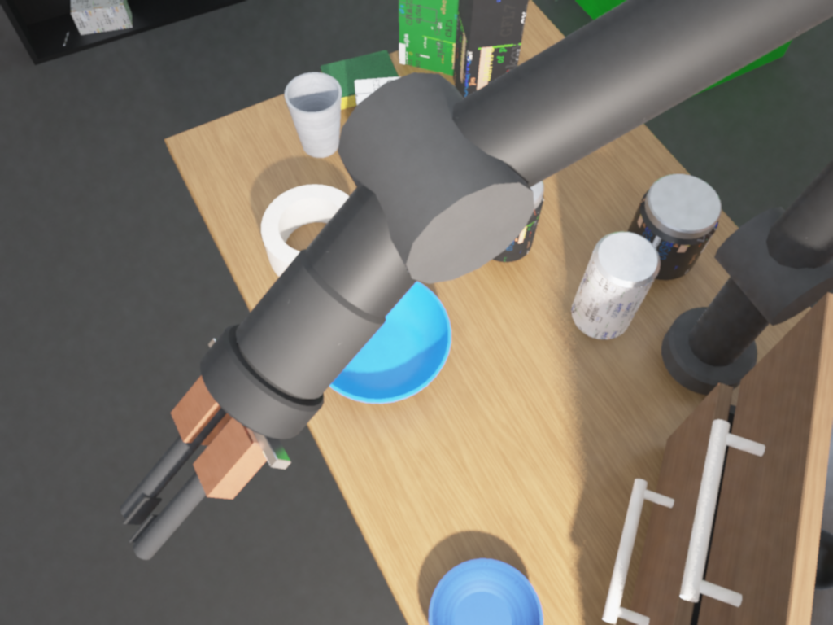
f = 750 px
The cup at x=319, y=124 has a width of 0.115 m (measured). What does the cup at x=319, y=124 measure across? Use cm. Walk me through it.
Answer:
Actual size: about 11.5 cm (as stated)
So the width is 11.5 cm.
